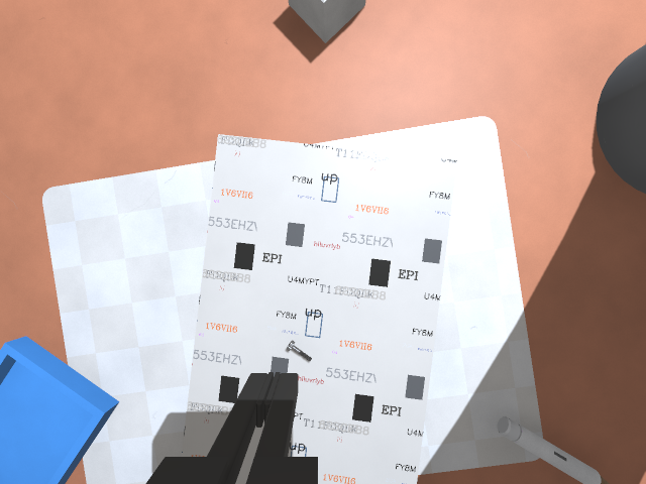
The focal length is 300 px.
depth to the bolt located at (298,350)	8.1 inches
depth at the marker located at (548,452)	8 inches
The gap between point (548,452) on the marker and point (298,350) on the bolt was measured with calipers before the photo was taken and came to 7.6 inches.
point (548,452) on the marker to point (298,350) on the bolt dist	7.6 inches
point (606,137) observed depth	8.5 inches
